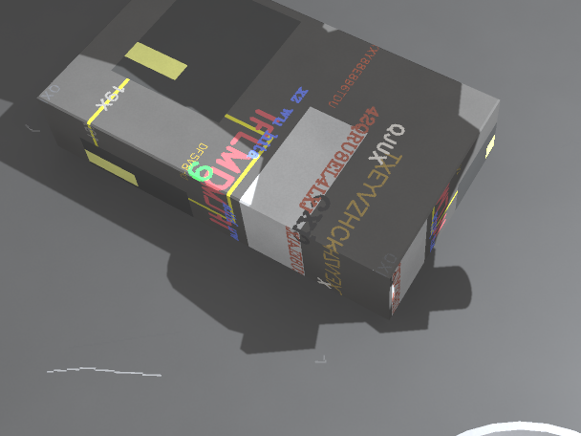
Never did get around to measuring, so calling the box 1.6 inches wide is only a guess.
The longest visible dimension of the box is 7 inches.
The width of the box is 4.1 inches.
